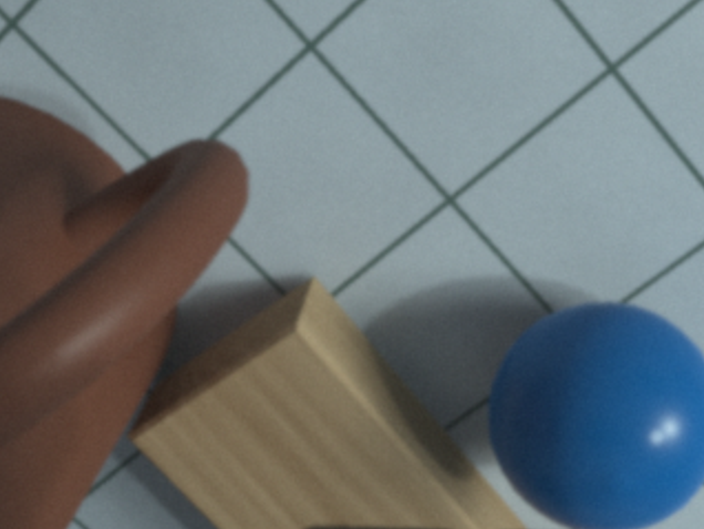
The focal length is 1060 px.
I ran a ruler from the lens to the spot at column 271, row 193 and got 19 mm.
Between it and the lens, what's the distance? It looks closer to 19.1 cm, so I'd double-check that 19 mm.
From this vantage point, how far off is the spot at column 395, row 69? Roughly 18 cm.
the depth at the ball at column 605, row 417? Roughly 15.9 cm.
